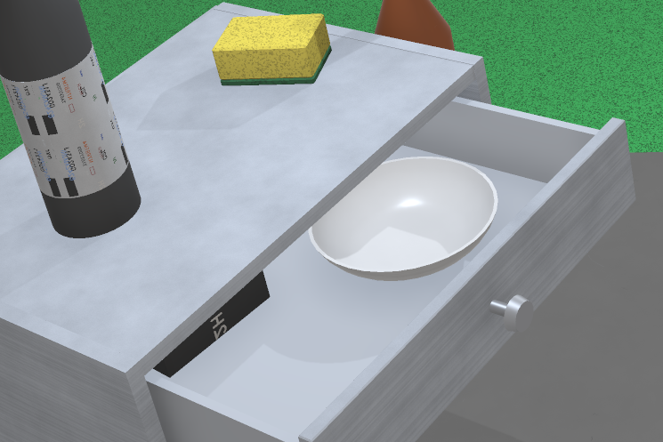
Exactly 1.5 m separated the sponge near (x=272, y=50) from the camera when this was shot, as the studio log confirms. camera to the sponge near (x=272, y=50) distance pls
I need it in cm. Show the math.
Distance ~ 150.0 cm (given)
No estimate is needed, so the answer is 150.0 cm.
